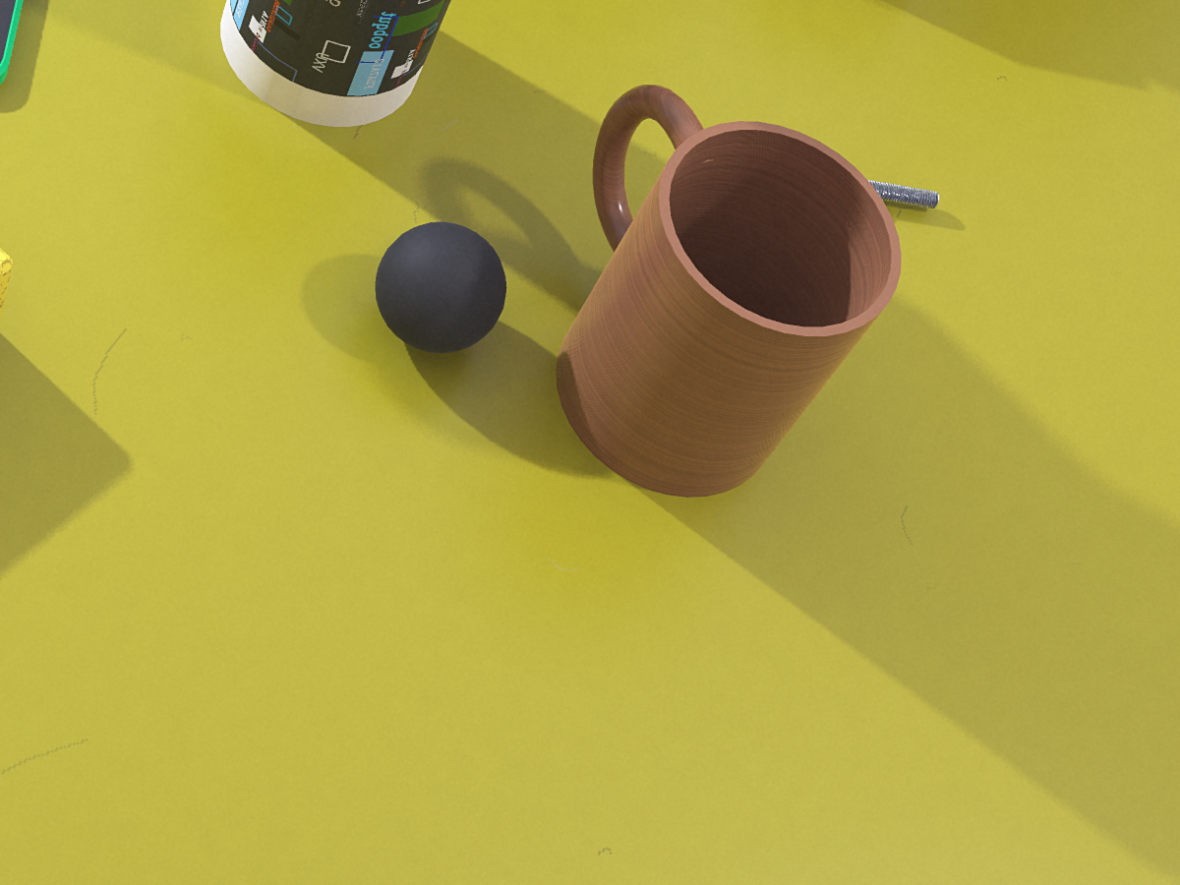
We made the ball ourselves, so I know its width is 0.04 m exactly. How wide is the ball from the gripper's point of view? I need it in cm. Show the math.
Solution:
Physical span = 4.0 cm (from the question)
No estimate is needed, so the answer is 4.0 cm.
